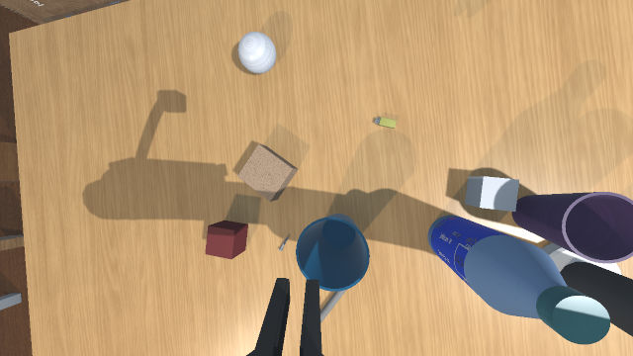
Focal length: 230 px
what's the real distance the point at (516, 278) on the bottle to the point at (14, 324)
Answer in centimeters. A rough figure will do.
~232 centimetres
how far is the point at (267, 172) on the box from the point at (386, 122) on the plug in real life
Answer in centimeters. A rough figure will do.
~19 centimetres
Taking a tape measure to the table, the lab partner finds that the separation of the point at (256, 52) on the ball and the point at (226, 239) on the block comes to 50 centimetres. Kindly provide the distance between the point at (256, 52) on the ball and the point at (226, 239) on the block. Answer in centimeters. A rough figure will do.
50 centimetres
